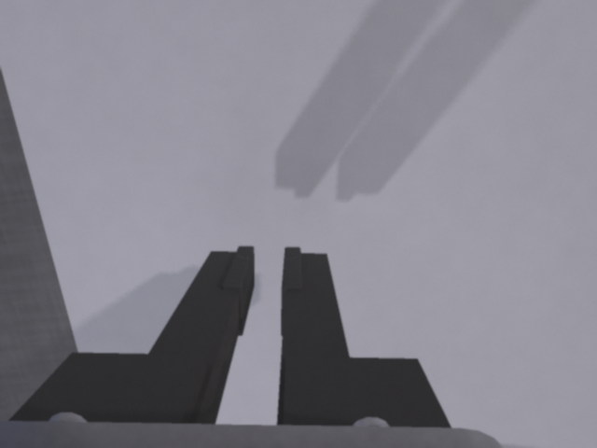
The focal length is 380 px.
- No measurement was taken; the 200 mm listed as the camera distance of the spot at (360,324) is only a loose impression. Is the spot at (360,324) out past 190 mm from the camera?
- no
